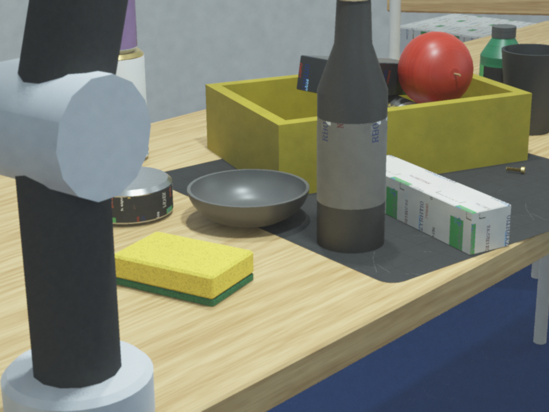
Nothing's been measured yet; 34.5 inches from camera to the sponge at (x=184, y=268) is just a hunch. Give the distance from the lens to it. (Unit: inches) 33.2 inches
